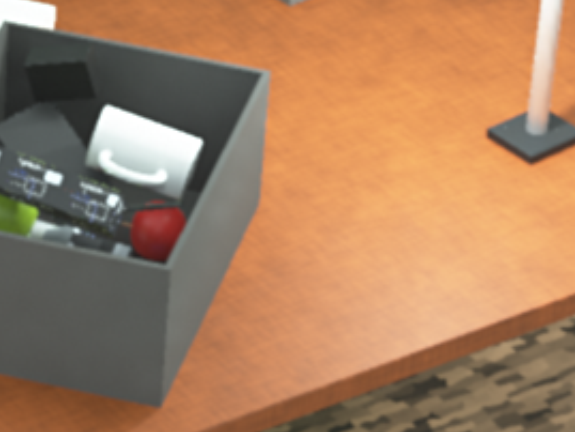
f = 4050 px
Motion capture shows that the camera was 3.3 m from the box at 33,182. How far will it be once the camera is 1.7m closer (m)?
1.6m
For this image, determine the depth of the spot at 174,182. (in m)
3.44m
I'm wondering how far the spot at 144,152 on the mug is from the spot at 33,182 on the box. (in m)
0.16m
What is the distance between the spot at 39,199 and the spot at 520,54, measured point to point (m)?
0.69m
